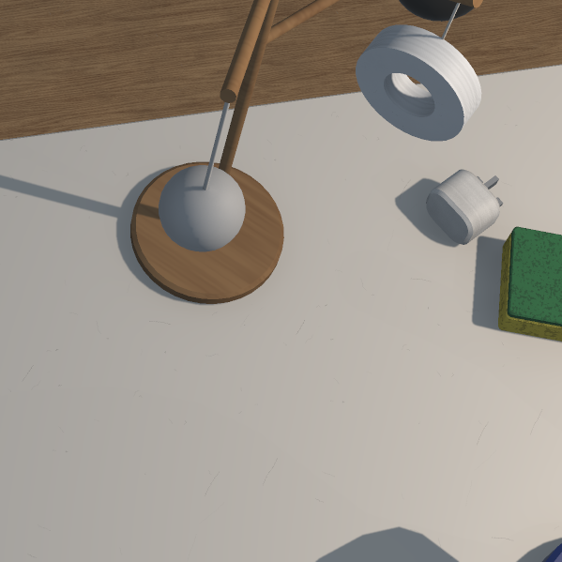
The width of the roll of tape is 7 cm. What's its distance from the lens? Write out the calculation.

Real size = 7.0 cm (your figure)
Edges: (368, 45), (468, 119)
Size in pixels = √((468 - 368)² + (119 - 45)²) = 124 px
Focal length ≈ 1640 px
Distance from the camera = focal length × real size / size in pixels = 1640 × 7.0 / 124 = 92.6 cm
